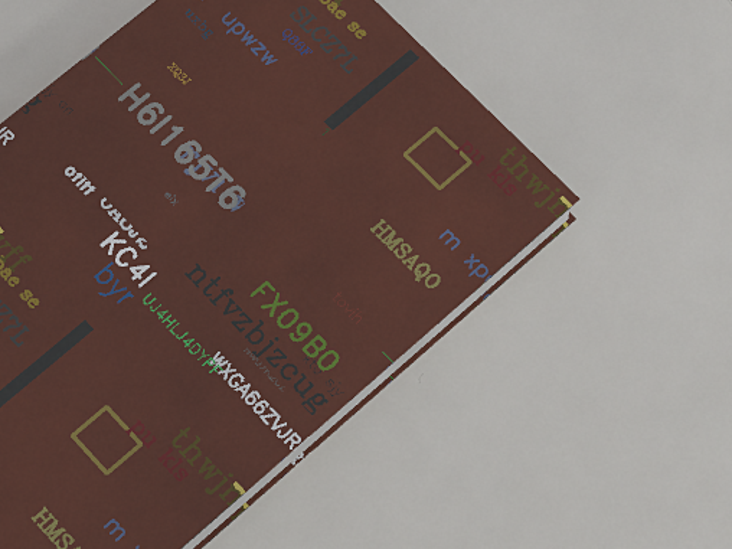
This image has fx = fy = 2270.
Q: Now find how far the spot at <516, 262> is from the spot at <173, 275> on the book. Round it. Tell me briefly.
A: Estimated: 0.1 m.
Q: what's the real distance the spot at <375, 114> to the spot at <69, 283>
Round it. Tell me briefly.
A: Close to 0.1 m.
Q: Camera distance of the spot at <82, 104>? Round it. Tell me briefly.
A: Approximately 0.69 m.
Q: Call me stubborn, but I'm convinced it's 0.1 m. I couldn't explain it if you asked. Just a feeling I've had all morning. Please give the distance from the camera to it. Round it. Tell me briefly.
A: I'd estimate 0.69 m.
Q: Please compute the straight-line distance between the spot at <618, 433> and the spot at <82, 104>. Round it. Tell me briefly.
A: Around 0.19 m.
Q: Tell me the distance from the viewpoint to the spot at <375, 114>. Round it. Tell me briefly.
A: The spot at <375, 114> sits about 0.68 m away.
